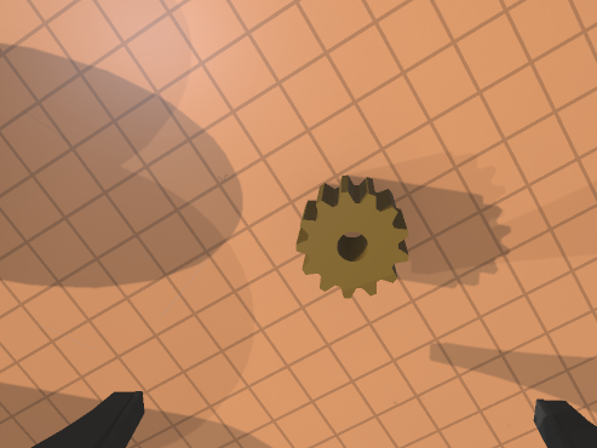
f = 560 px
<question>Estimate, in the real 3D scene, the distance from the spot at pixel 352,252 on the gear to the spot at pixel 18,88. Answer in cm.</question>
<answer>Approx. 8.4 cm.</answer>
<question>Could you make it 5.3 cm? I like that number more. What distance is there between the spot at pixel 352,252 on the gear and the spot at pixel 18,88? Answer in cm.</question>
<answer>Approx. 8.4 cm.</answer>
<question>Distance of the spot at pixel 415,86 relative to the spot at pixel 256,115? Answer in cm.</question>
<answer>Approx. 3.6 cm.</answer>
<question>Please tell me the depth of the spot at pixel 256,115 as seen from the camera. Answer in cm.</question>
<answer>Approx. 12.7 cm.</answer>
